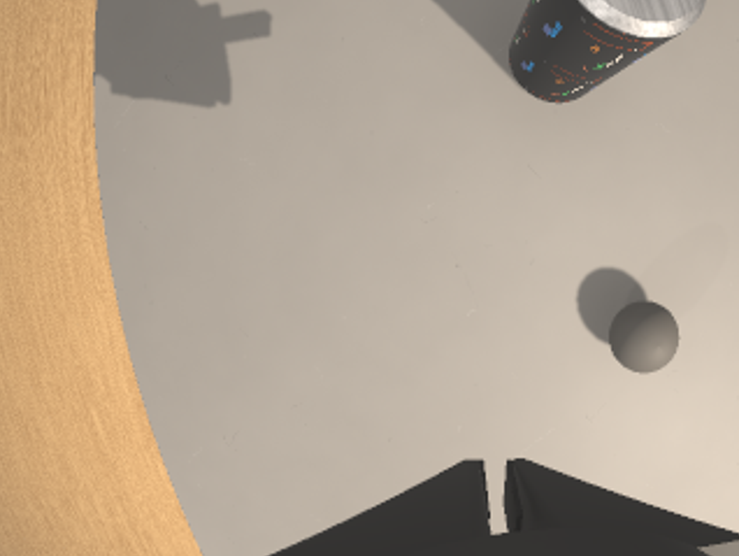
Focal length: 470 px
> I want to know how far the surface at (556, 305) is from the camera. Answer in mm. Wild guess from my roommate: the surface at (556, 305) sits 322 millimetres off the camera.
Estimated at 263 millimetres.
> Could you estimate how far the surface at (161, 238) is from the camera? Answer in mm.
295 millimetres, roughly.
